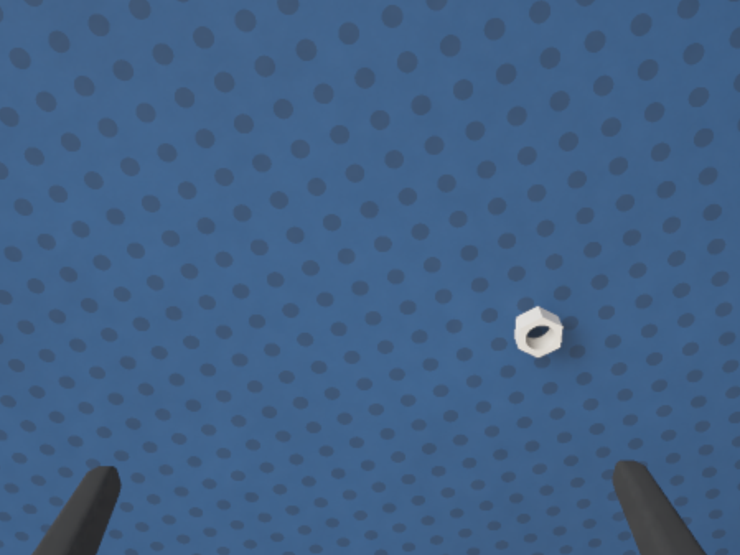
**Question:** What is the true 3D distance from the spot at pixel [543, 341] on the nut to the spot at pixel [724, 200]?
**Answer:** 4.9cm

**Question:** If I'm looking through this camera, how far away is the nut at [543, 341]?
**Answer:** 16cm

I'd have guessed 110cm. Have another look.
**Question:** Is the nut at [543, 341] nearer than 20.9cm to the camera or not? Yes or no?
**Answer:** Yes

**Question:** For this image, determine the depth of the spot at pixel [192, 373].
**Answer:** 16.7cm

